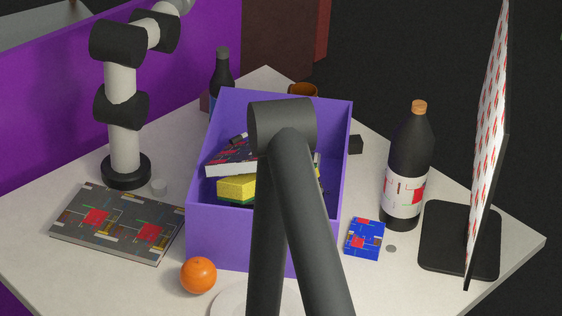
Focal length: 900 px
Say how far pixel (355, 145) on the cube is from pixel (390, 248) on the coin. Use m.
Roughly 0.32 m.
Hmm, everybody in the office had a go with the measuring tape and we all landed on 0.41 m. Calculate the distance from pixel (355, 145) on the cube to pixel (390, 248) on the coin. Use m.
0.41 m.
